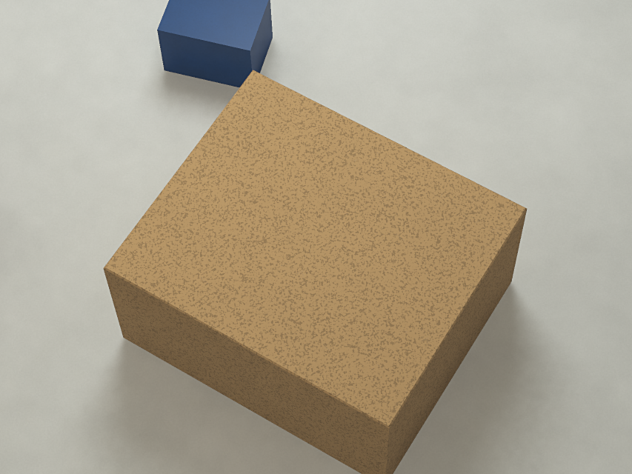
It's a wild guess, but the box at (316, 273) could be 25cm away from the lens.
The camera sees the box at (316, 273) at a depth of 82cm.
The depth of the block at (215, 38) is 95cm.
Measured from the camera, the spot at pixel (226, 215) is 84cm away.
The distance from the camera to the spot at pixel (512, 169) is 95cm.
